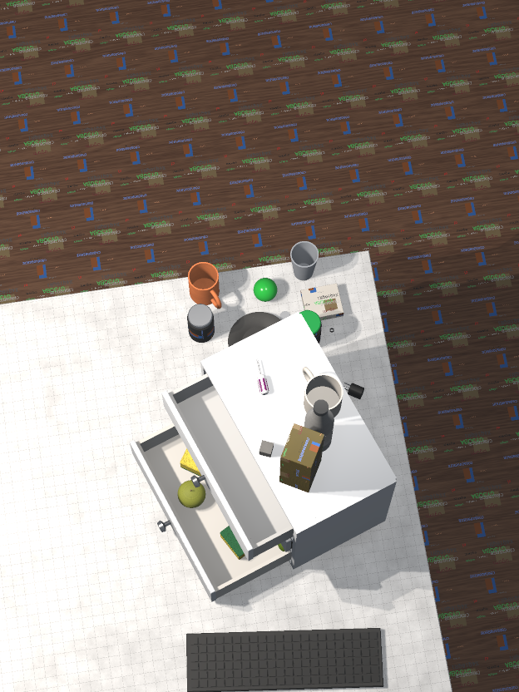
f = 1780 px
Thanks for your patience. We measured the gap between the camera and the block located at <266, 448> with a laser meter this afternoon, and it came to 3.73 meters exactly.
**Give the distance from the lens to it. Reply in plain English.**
Measured from the camera, the block located at <266, 448> is 3.73 meters away.

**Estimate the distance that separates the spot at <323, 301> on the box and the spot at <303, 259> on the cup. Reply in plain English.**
The segment joining the spot at <323, 301> on the box and the spot at <303, 259> on the cup has a length of 0.12 meters.

